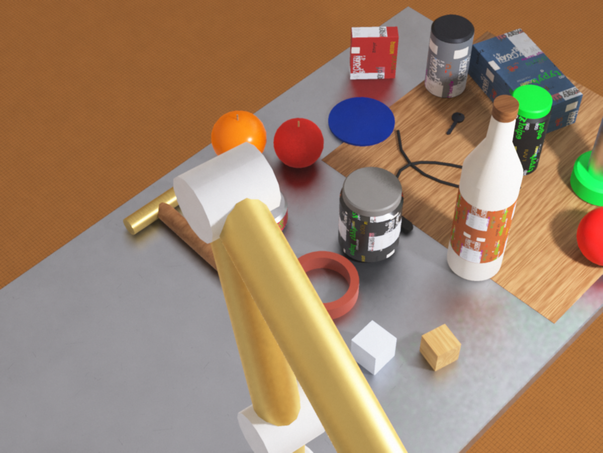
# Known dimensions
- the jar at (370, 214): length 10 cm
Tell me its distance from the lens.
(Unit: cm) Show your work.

Actual size ≈ 10.0 cm, as given
Opposite edges: (366, 262), (374, 167)
Size in the image = sqrt((374 - 366)^2 + (262 - 167)^2) = 95 px
Focal length ≈ 1040 px
Distance from the camera = focal length * actual size / size in the image = 1040 * 10.0 / 95 = 109.5 cm
